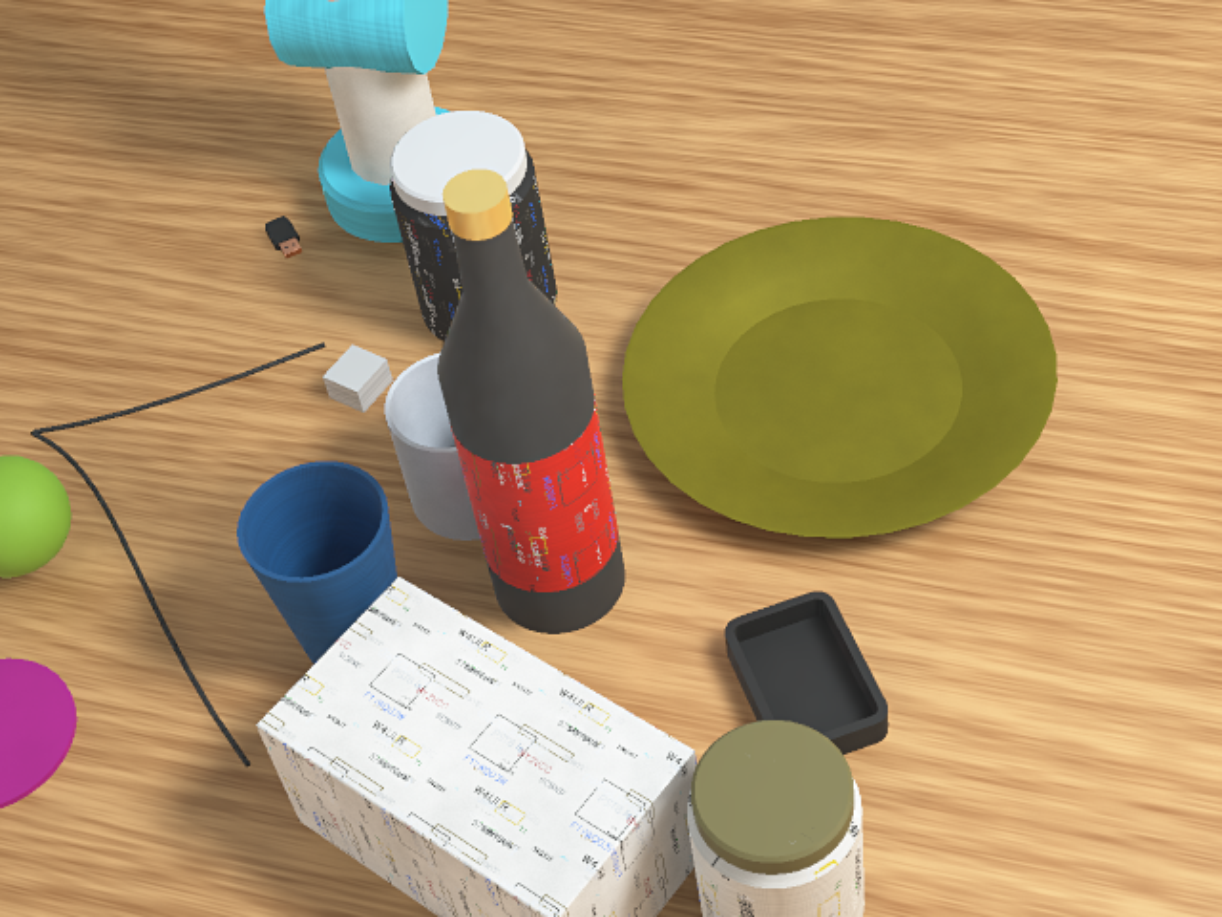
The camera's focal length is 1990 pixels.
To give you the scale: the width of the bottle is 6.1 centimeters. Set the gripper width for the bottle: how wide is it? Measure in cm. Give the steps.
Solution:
True size: about 6.1 cm (from the question)
There's nothing to calculate: the width is 6.1 cm.
